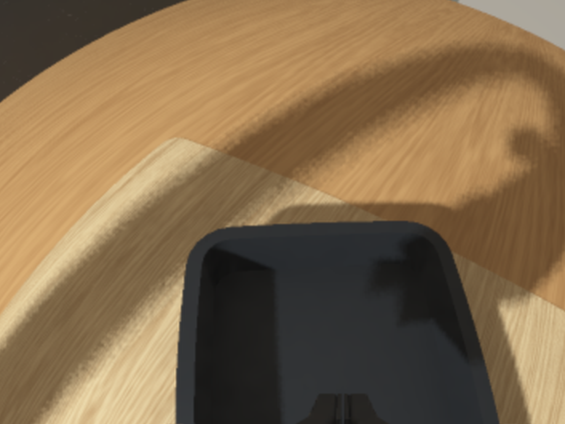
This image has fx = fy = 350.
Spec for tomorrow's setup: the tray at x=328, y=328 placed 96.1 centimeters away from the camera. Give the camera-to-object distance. about 16.4 centimeters
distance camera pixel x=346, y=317 about 16.8 centimeters
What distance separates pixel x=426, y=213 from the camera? about 21.9 centimeters
